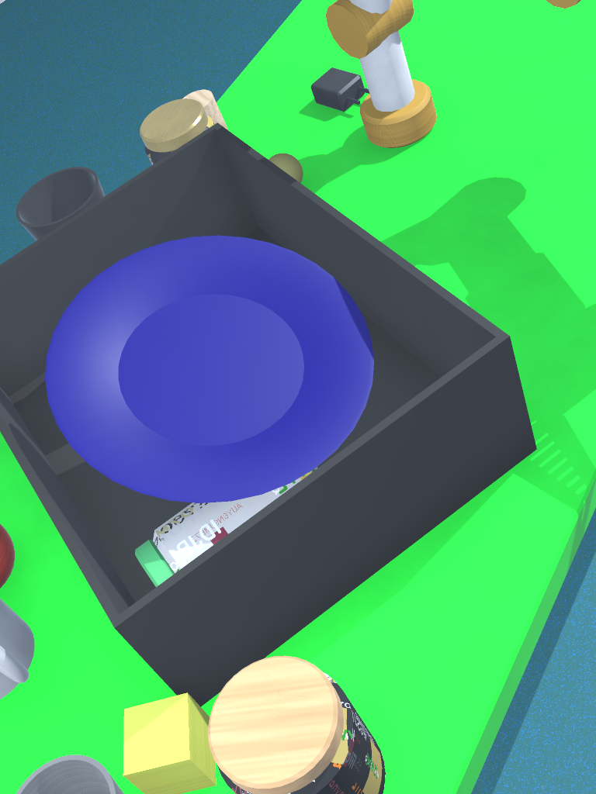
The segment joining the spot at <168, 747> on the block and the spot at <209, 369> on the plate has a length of 26 centimetres.
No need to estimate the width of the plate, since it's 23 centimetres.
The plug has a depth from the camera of 107 centimetres.
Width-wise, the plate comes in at 23 centimetres.
